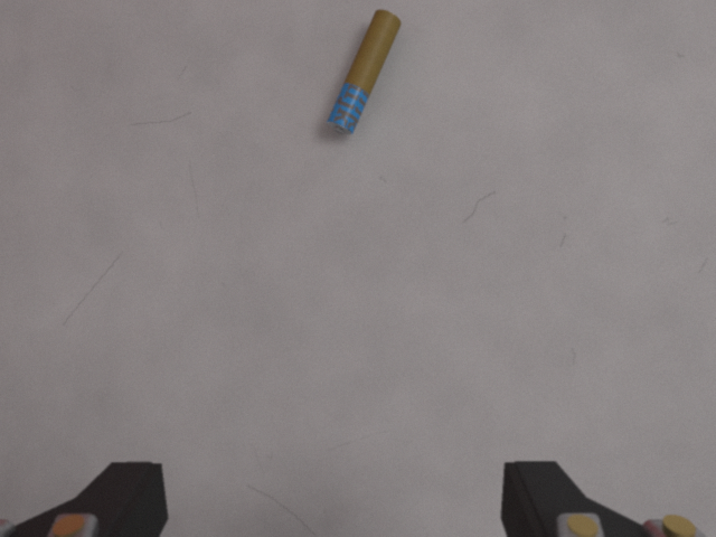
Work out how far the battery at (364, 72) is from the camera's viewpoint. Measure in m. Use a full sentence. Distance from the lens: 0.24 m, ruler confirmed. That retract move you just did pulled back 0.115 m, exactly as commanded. The camera sees the battery at (364, 72) at a depth of 0.24 m.
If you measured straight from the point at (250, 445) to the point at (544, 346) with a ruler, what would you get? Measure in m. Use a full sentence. The distance from the point at (250, 445) to the point at (544, 346) is 0.139 m.
